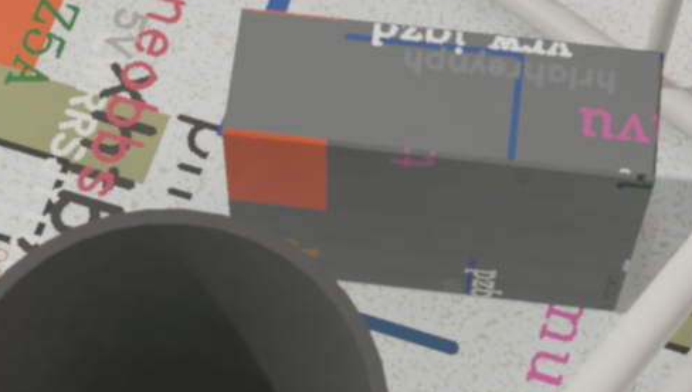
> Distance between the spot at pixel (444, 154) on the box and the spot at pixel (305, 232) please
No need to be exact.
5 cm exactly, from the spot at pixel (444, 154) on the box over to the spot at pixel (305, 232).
5 cm
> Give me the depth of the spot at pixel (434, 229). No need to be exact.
45 cm
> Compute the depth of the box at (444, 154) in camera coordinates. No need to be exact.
42 cm
